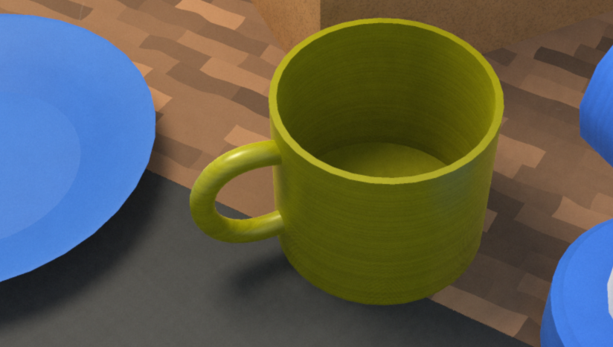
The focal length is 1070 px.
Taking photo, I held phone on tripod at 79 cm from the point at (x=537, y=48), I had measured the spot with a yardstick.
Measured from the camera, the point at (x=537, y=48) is 79 cm away.
